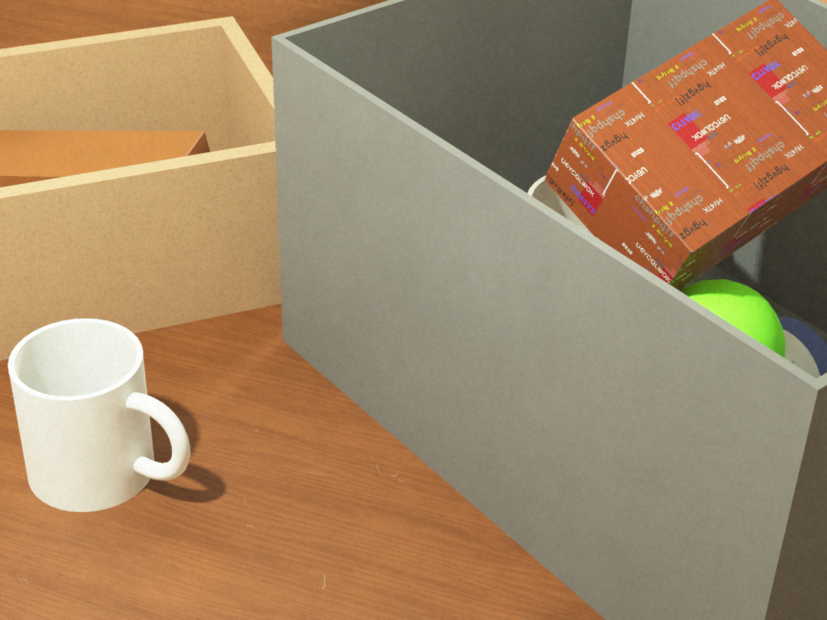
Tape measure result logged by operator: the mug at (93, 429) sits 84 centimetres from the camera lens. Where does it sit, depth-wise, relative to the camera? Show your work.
Depth ≈ 84.0 cm (from the question)
So the depth is 84.0 cm.
